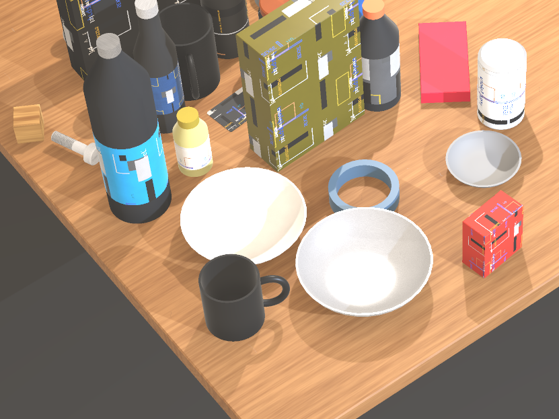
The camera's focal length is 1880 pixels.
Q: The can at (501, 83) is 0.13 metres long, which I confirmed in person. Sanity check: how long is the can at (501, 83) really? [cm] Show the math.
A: True size = 13.0 cm (your figure)
So the length is 13.0 cm.
